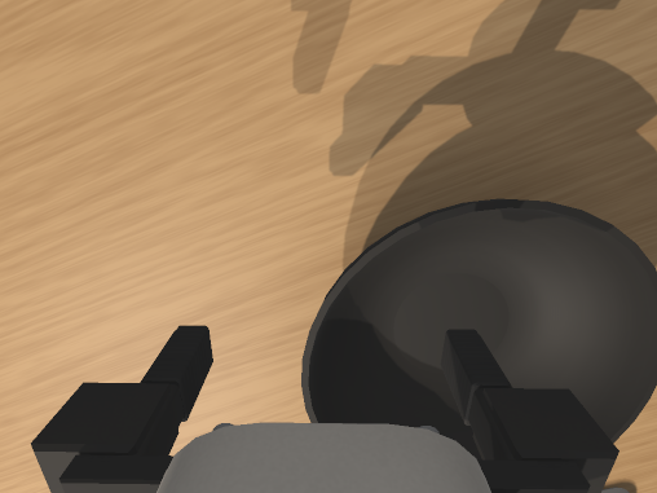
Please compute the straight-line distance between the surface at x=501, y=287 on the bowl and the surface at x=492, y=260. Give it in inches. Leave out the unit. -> 0.7
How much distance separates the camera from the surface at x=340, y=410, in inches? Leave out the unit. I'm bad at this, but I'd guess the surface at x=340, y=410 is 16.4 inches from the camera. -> 7.2
